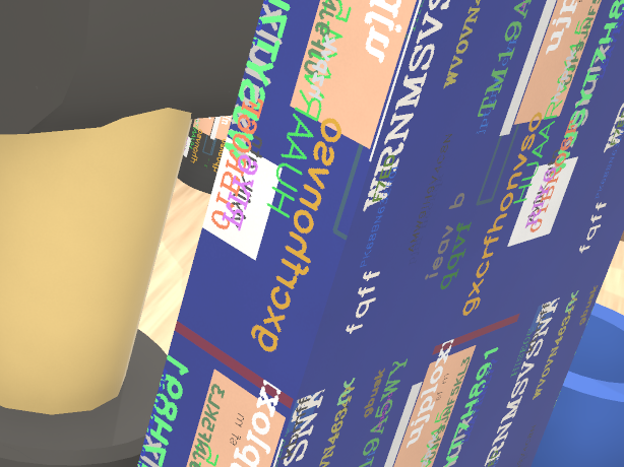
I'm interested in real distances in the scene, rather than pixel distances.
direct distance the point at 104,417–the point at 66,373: 2.6 cm
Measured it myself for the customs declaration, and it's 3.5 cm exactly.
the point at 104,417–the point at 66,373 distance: 3.5 cm
